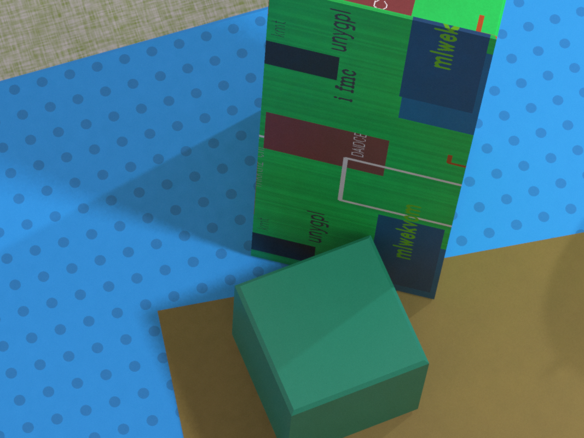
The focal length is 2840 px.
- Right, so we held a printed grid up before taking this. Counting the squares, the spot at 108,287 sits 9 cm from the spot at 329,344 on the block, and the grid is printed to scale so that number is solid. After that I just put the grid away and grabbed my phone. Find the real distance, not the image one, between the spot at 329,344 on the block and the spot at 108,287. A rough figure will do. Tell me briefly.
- It's 9 cm.
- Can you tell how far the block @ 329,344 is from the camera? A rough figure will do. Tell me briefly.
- 87 cm from the camera.
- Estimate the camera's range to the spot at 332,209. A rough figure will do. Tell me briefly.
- The camera is 87 cm from the spot at 332,209.
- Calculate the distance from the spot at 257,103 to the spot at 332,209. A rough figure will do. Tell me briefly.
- Straight line: 8 cm.
